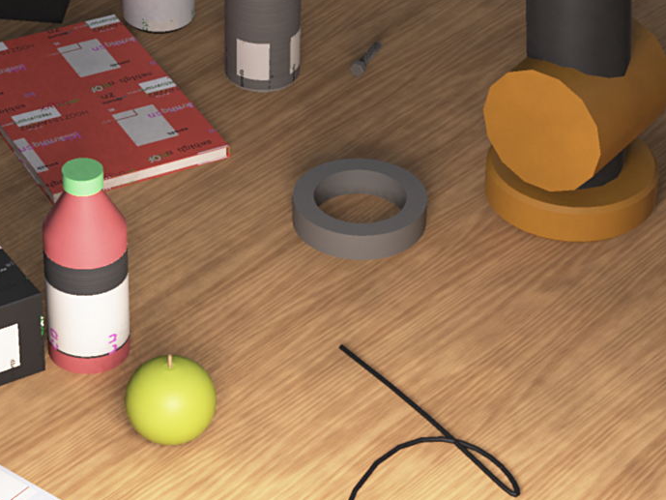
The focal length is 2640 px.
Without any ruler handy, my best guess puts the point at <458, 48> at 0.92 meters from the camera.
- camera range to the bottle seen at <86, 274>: 1.94 meters
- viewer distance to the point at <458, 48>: 2.39 meters
